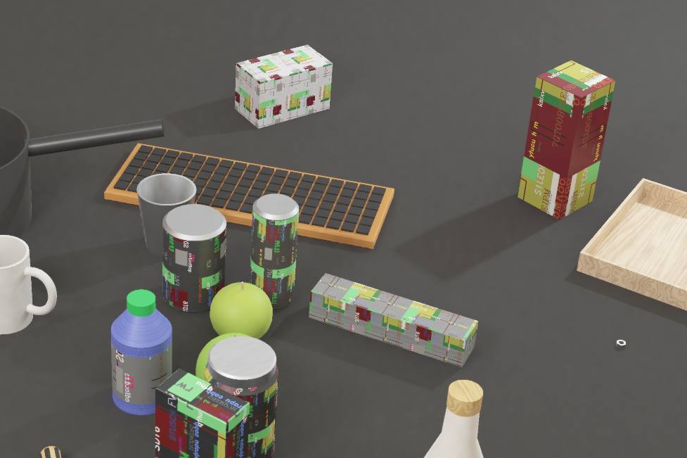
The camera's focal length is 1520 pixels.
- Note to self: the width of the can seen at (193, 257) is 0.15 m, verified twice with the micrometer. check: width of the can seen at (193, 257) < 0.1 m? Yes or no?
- no
